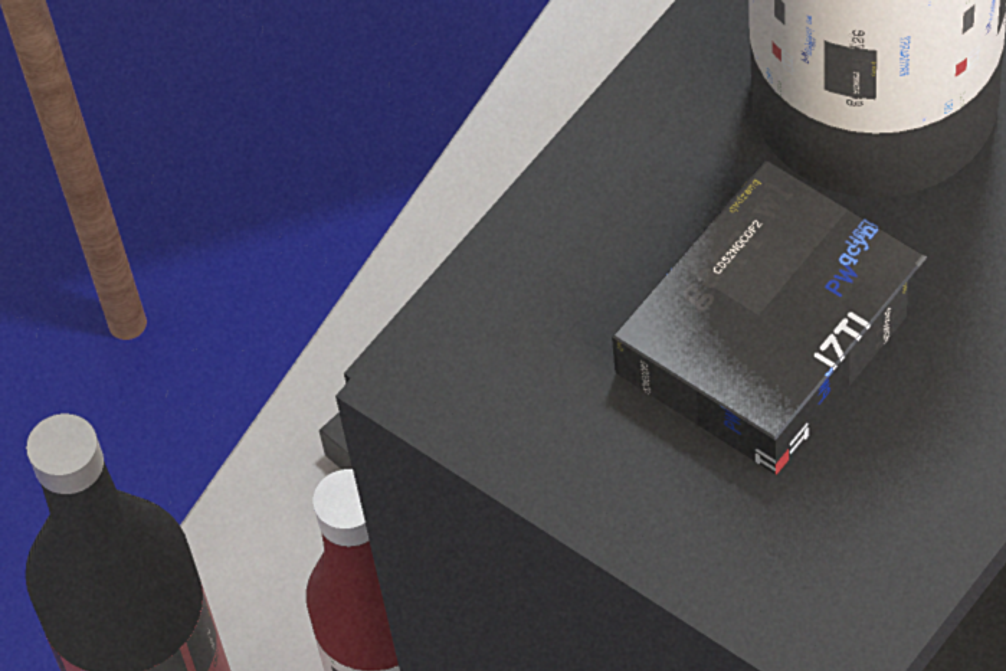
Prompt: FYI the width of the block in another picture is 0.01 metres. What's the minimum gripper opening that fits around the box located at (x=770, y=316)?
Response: Just about 0.09 metres.

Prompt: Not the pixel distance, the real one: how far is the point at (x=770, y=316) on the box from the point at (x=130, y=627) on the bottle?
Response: About 0.52 metres, straight-line.

